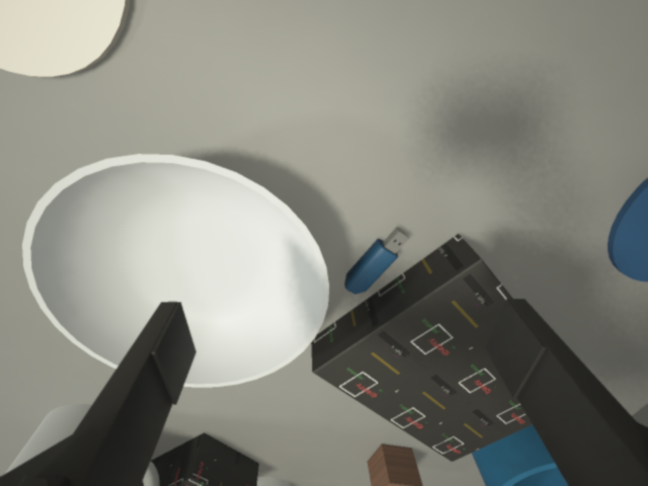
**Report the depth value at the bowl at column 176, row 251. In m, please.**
0.172 metres.

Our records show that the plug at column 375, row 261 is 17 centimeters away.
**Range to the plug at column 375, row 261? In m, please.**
0.17 metres.

